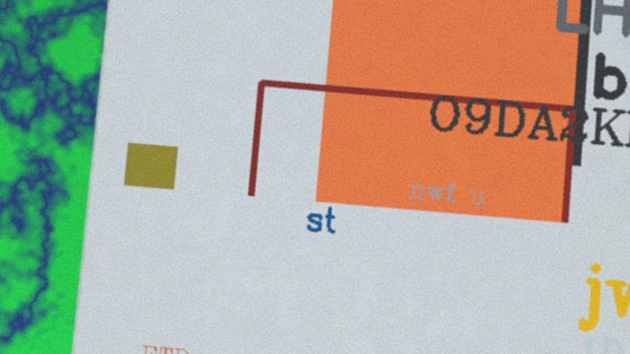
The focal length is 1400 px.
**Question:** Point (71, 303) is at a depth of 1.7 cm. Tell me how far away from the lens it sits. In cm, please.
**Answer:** That 1.7 cm doesn't fit this picture. I'd estimate 39.8 cm.

